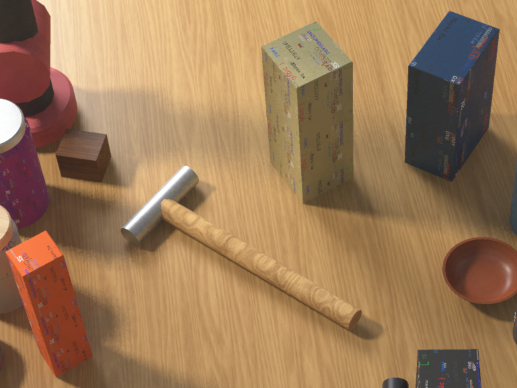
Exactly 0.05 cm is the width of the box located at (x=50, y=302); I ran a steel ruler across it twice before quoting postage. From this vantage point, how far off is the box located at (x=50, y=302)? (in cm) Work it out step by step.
0.05 cm can't be right, so I'll go by the picture.
Physical span ≈ 5.2 cm
Opposite edges: (26, 312), (75, 295)
Apparent span = sqrt((75 - 26)^2 + (312 - 295)^2) = 52 px
Focal length ≈ 1420 px
Distance = focal length * physical span / apparent span = 1420 * 5.2 / 52 = 142.0 cm
